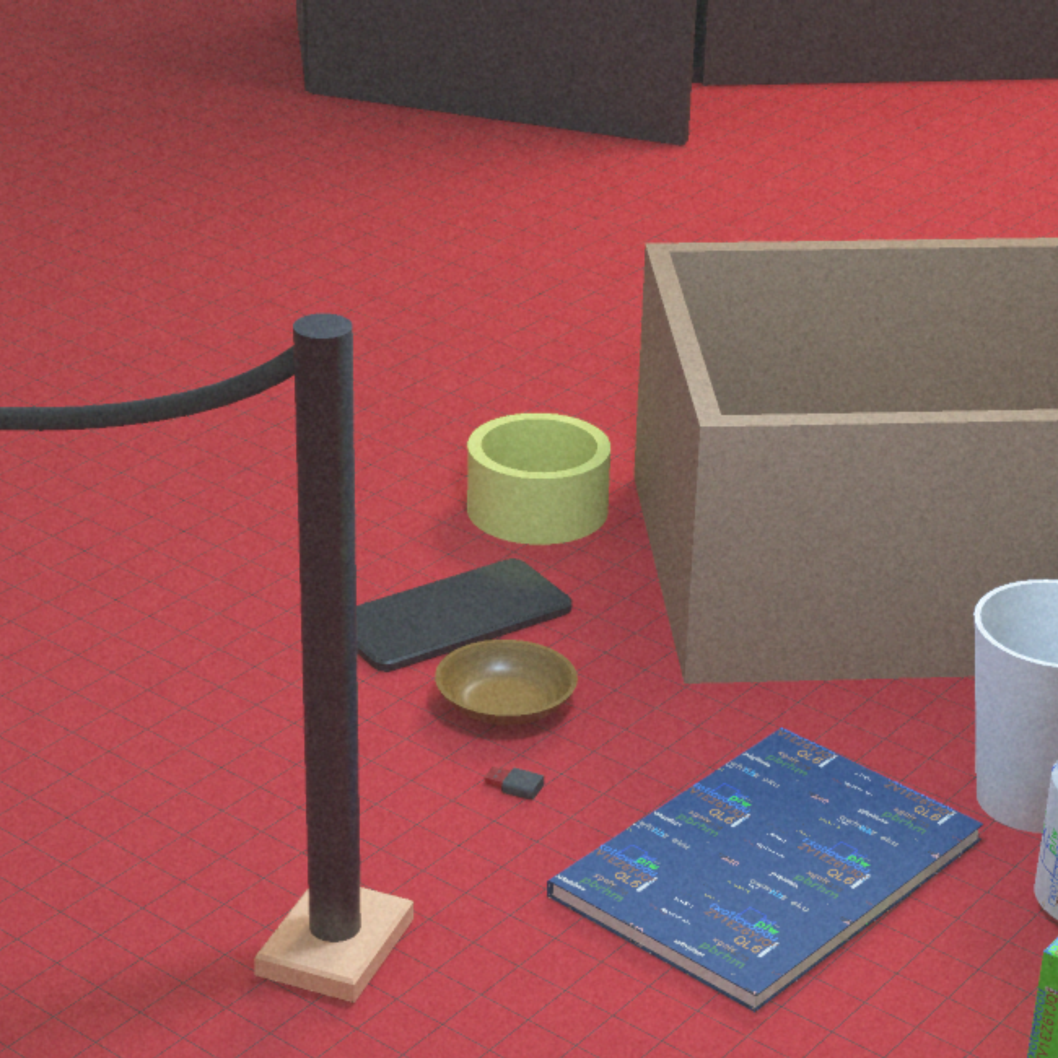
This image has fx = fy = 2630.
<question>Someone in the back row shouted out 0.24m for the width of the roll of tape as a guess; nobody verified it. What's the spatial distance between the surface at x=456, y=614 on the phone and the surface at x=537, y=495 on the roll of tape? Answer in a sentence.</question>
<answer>A straight line from the surface at x=456, y=614 on the phone to the surface at x=537, y=495 on the roll of tape would be 0.12m long.</answer>
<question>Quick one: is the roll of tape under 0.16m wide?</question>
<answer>yes</answer>
